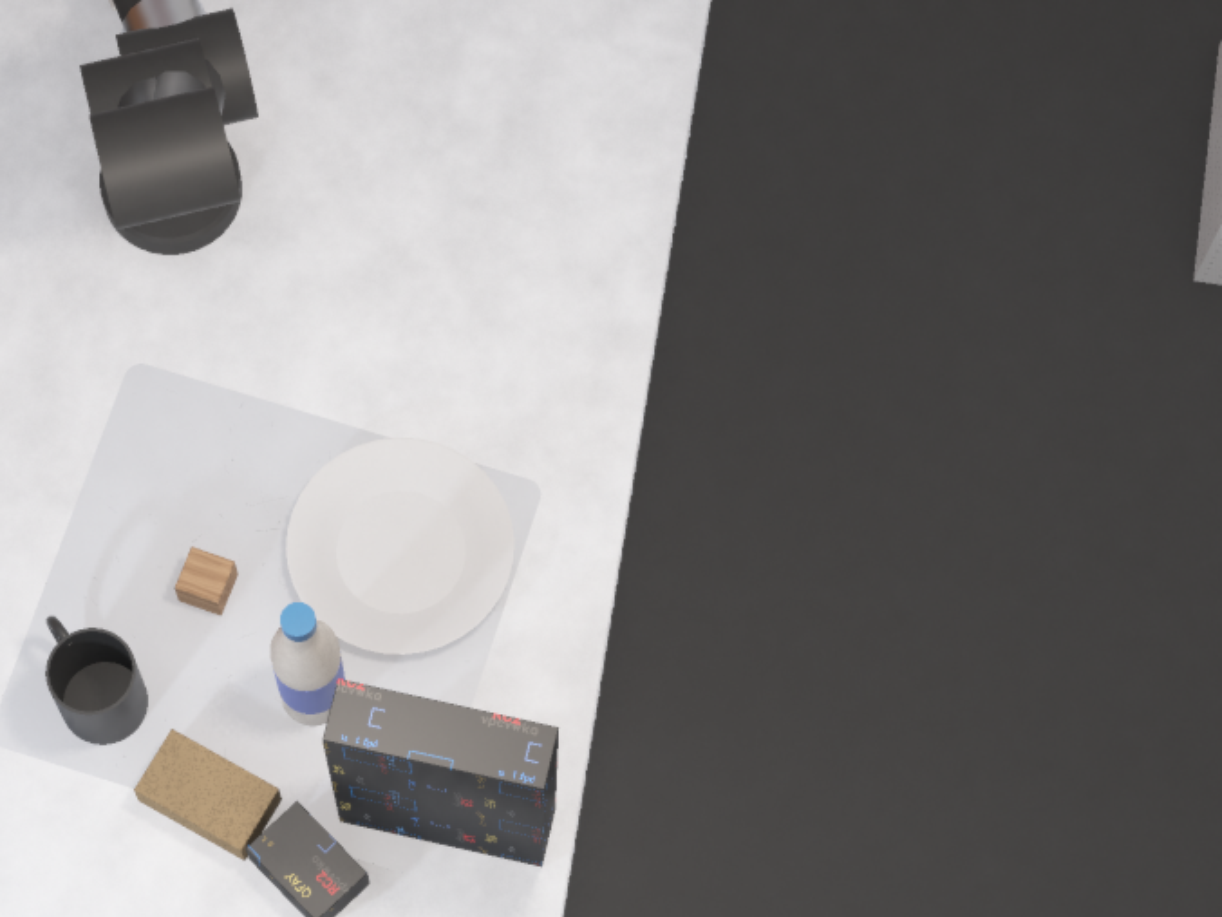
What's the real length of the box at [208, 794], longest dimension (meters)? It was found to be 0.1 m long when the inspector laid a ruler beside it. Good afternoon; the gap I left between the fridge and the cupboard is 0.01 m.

0.1 m

